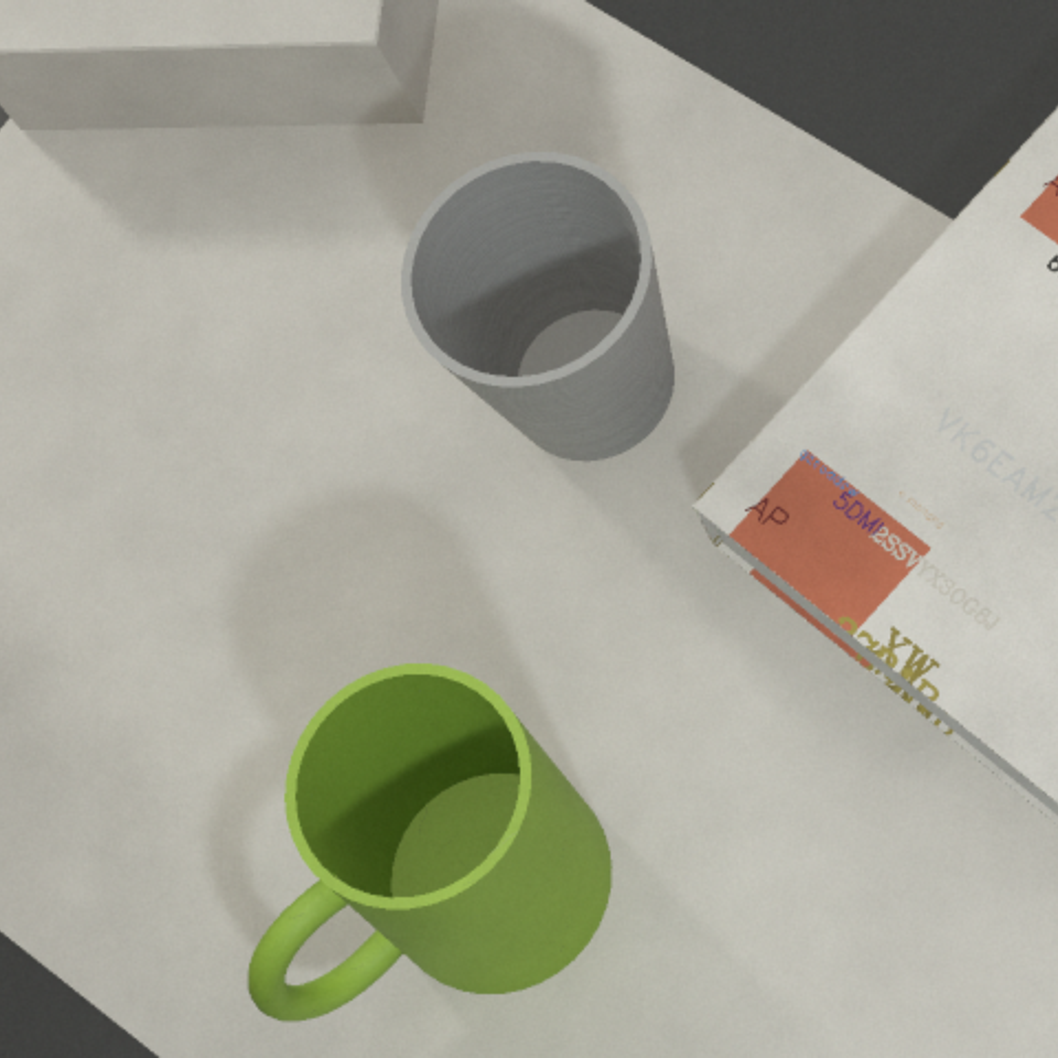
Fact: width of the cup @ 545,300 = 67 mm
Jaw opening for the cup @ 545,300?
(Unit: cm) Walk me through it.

Real size = 6.7 cm (as stated)
No estimate is needed, so the answer is 6.7 cm.
